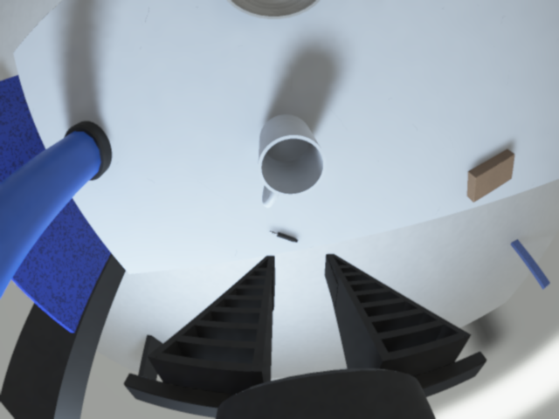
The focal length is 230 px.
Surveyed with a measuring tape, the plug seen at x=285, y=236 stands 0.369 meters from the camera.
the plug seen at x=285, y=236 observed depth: 0.369 meters.
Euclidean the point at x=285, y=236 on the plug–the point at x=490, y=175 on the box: 0.398 meters.
